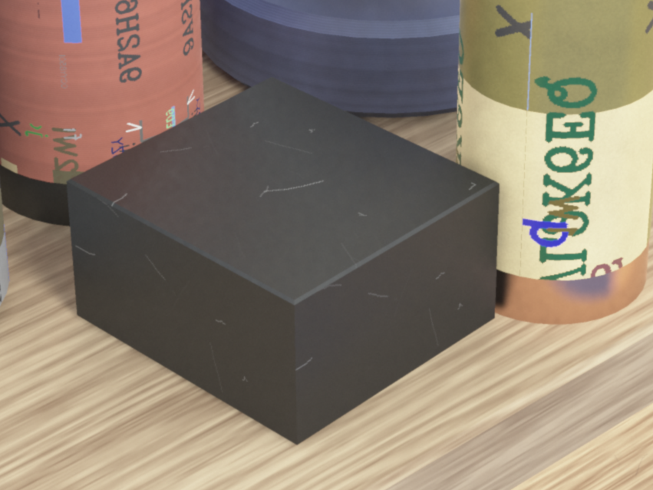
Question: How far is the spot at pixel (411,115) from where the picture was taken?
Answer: 76.7 cm

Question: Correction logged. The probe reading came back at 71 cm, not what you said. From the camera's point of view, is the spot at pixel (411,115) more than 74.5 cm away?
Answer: no

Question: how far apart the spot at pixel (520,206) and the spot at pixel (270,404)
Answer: 8.3 cm

